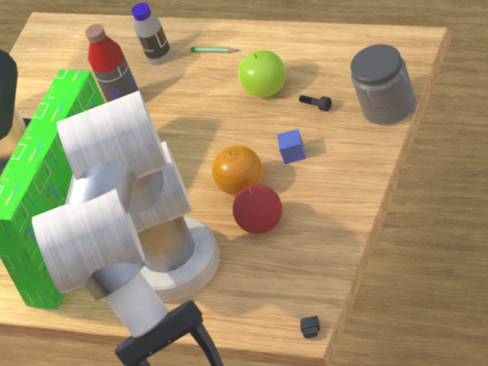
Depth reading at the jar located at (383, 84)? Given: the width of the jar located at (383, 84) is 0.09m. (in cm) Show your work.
Physical size ≈ 9.0 cm (as stated)
Edge pixels: (356, 93), (408, 75)
Size in the image = √((408 − 356)² + (93 − 75)²) = 55 px
Focal length ≈ 2070 px
Depth = focal length × physical size ÷ size in the image = 2070 × 9.0 ÷ 55 = 338.7 cm
